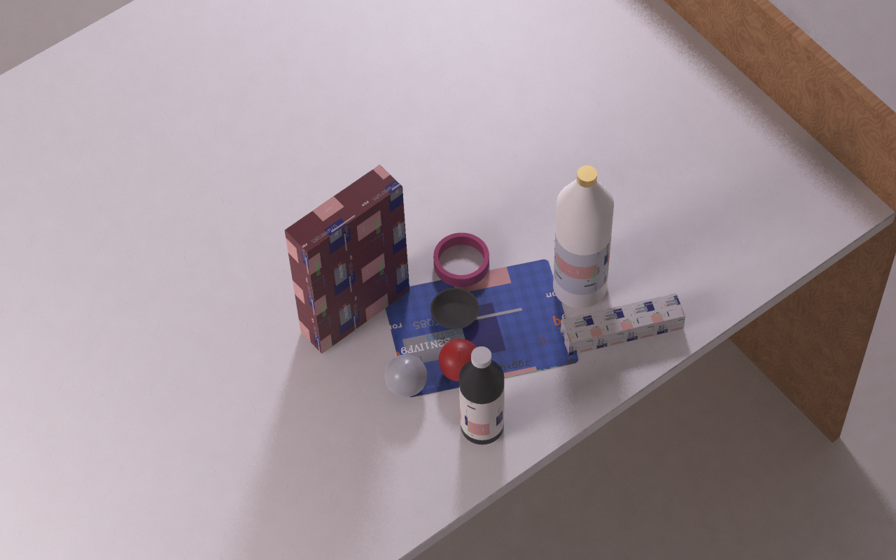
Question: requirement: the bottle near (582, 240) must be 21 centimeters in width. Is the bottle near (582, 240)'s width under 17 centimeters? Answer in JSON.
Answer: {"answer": true}

